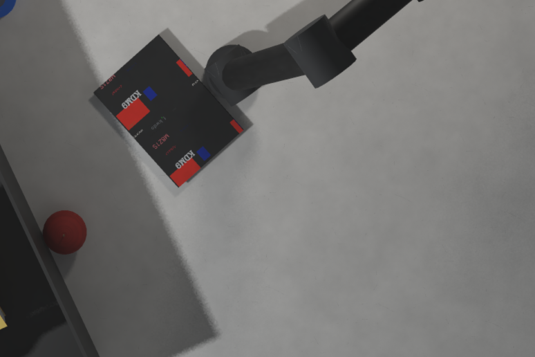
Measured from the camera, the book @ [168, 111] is 11.6 ft away.
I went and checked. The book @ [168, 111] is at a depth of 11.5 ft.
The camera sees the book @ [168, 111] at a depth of 11.5 ft.
